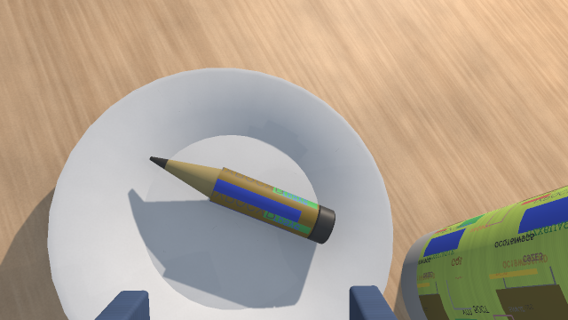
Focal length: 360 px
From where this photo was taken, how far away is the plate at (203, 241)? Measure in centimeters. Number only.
17
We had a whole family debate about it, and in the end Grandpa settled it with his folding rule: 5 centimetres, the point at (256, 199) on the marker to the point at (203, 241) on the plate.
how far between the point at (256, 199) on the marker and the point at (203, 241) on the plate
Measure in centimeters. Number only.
5
